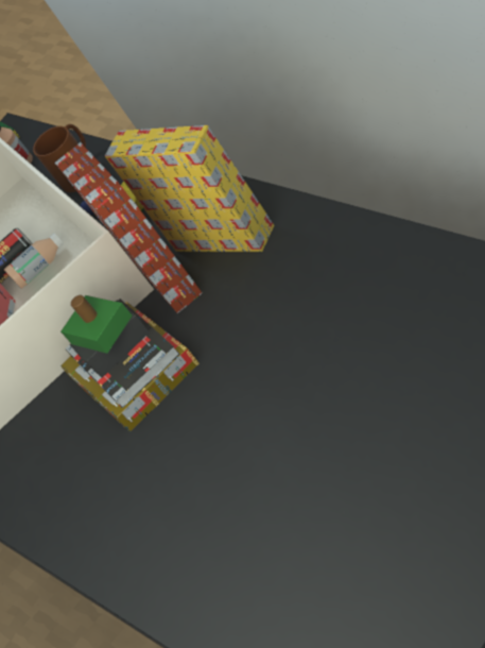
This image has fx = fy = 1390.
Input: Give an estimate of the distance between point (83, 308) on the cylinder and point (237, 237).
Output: 0.34m
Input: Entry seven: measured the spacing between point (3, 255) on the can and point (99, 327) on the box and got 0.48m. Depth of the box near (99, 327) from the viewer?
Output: 2.2m
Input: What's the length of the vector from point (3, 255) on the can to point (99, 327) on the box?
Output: 0.48m
